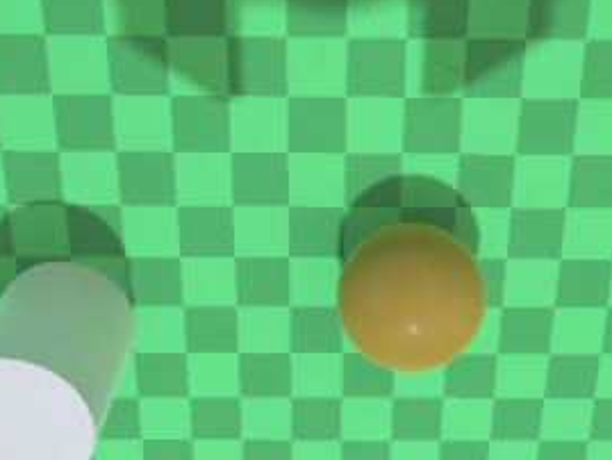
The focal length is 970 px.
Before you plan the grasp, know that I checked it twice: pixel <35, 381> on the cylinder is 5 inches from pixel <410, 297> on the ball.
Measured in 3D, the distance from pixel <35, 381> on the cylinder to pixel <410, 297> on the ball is 5 inches.
